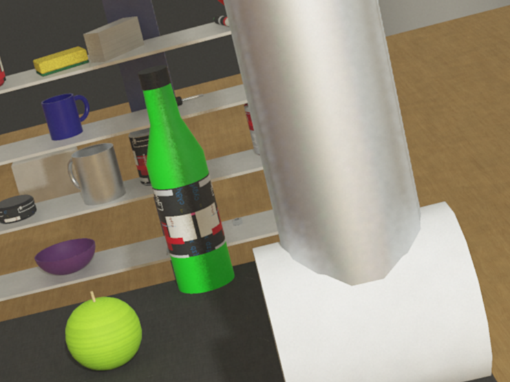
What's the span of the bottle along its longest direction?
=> 0.24 metres.
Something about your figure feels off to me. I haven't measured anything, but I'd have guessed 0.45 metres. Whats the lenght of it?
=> 0.24 metres.
